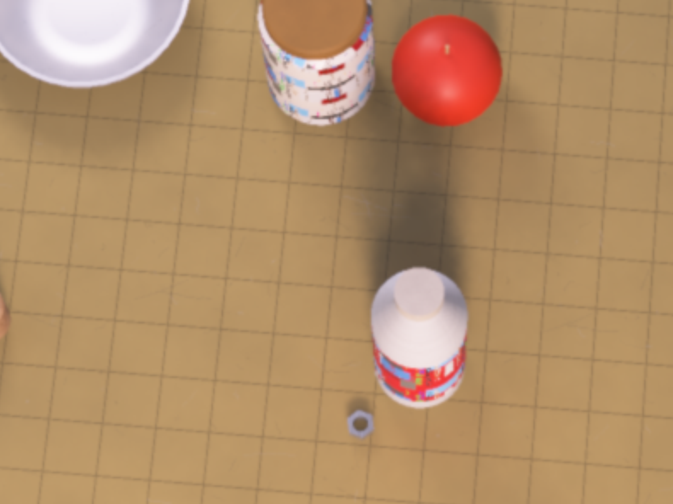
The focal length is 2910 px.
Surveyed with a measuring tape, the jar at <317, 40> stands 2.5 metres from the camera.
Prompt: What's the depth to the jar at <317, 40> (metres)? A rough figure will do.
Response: 2.5

